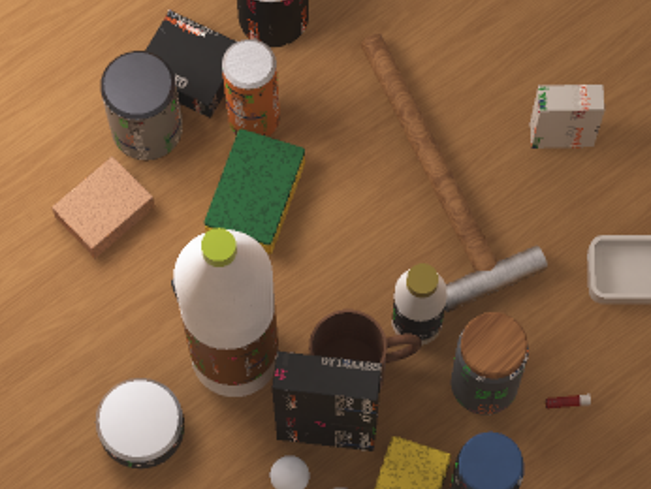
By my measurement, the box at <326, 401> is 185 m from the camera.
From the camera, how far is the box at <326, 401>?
Roughly 185 cm. The 185 m figure must have the wrong number or unit.
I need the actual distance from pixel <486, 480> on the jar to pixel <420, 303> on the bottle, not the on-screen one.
20 cm
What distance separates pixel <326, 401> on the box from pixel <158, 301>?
28 cm
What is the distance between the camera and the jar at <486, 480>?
183 cm
